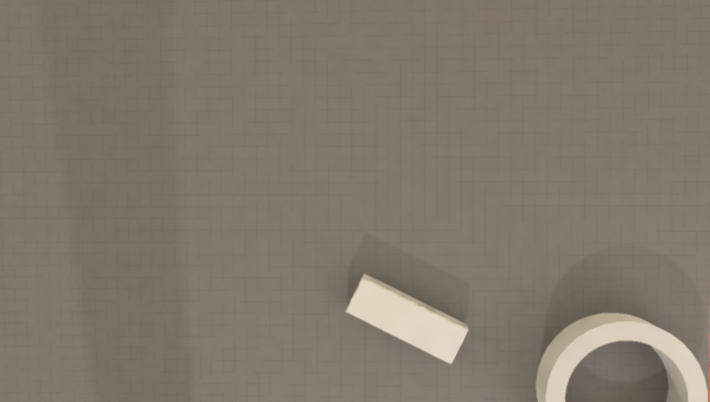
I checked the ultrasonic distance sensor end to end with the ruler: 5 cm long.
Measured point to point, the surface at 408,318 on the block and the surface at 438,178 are 9.5 cm apart.
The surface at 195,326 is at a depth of 35.6 cm.
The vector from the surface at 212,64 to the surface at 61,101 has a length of 10.9 cm.
